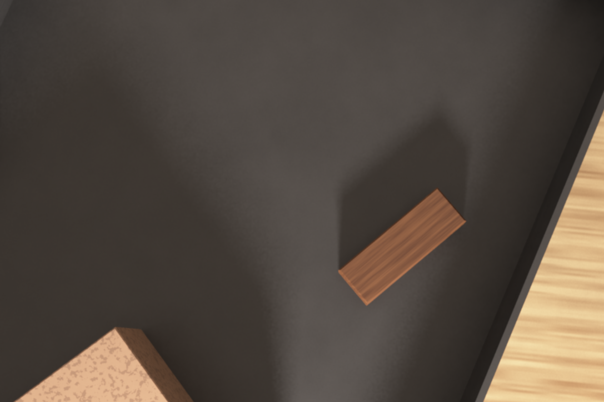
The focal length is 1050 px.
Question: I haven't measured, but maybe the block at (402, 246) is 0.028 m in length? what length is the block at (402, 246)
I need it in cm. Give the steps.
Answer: Depth ≈ 68.7 cm
Edge pixels: (351, 288), (451, 204)
Size in the image = √((451 - 351)² + (288 - 204)²) = 131 px
True size = depth × size in the image / focal length = 68.7 × 131 / 1050 = 8.6 cm
